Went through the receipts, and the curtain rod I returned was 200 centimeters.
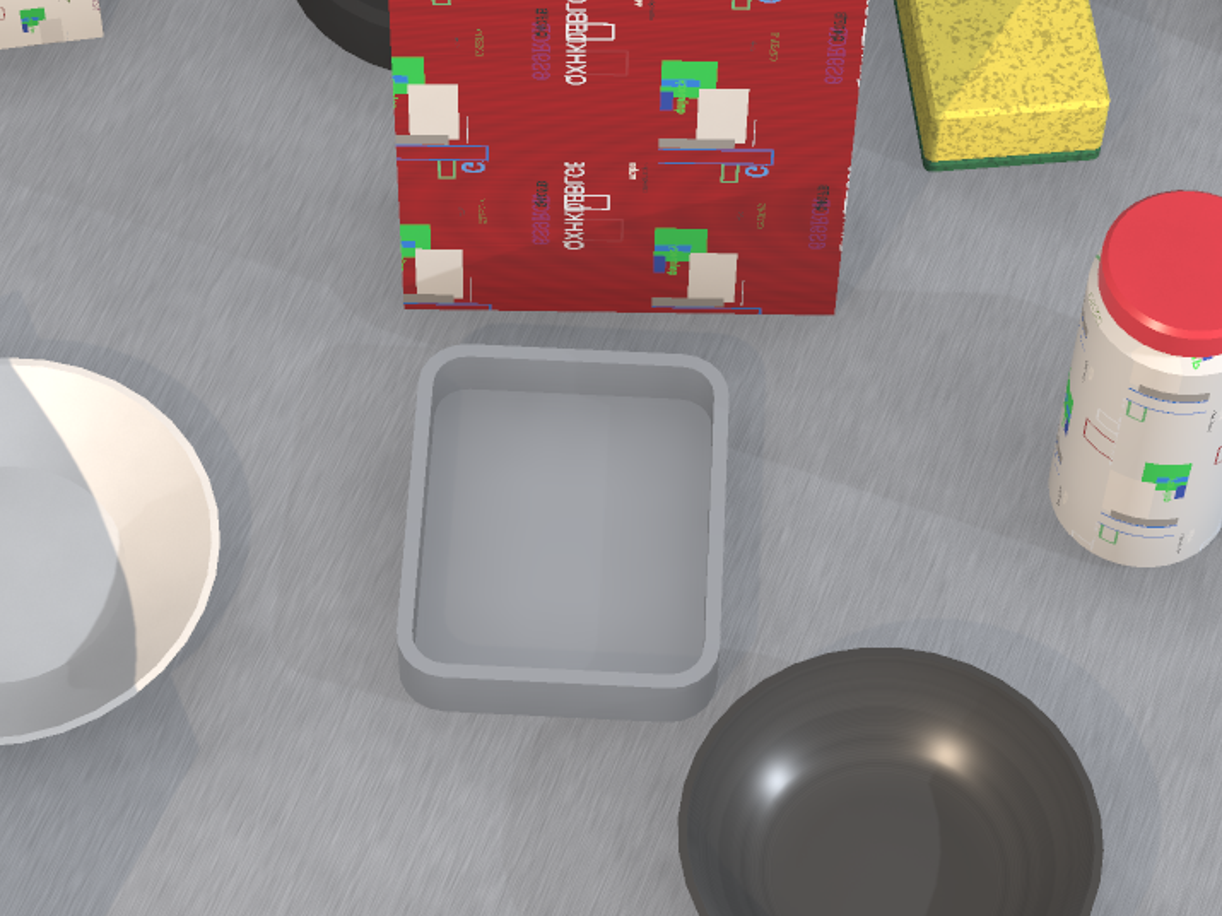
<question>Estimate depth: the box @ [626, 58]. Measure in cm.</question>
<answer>About 140 cm.</answer>
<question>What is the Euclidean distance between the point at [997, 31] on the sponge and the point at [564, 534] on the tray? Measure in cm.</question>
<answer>Approximately 26 cm.</answer>
